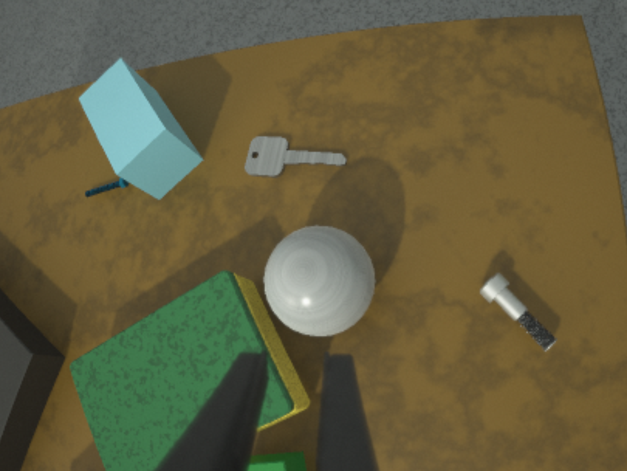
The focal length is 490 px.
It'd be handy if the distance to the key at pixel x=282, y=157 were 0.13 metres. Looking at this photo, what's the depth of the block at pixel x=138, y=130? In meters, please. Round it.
~0.24 metres
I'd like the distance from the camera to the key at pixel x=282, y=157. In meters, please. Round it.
~0.25 metres
